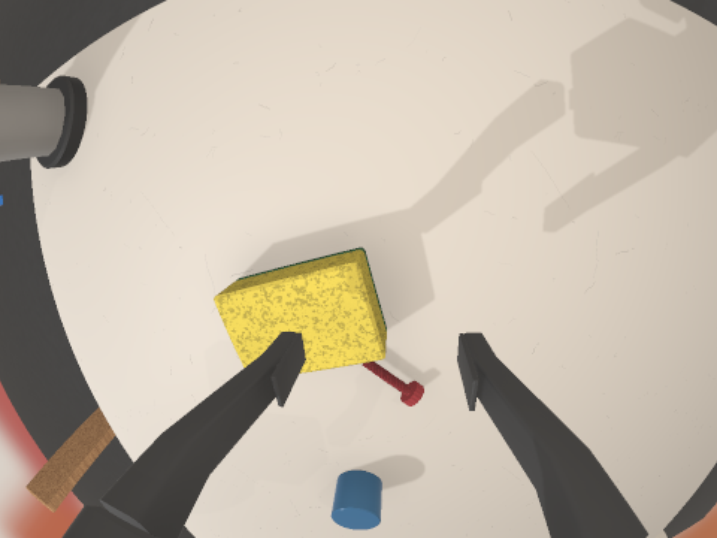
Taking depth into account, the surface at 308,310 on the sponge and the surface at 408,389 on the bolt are 3.9 inches apart.
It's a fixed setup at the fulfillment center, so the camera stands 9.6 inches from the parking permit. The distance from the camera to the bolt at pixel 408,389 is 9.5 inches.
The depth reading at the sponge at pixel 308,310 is 7.8 inches.
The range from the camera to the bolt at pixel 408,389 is 9.5 inches.
